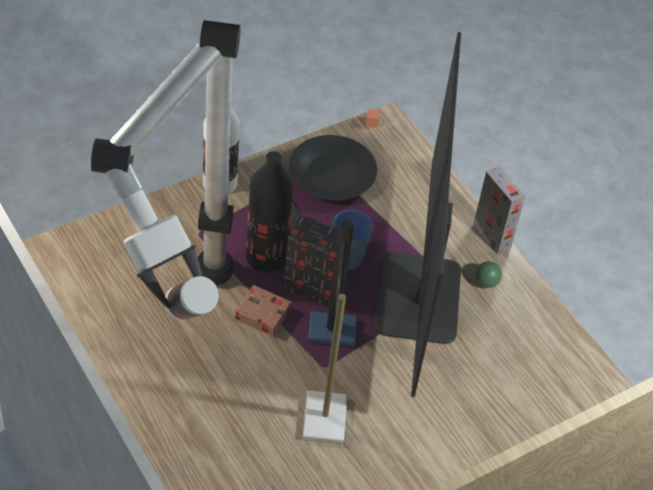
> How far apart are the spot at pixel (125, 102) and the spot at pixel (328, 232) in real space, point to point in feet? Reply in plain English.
Close to 5.1 feet.
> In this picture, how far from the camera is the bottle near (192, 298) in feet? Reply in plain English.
It's about 7.9 feet away.
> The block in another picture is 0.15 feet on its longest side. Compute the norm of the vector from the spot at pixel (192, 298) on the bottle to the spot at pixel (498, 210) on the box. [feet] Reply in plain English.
About 2.8 feet, straight-line.
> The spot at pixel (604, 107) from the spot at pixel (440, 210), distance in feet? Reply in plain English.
About 6.4 feet apart.
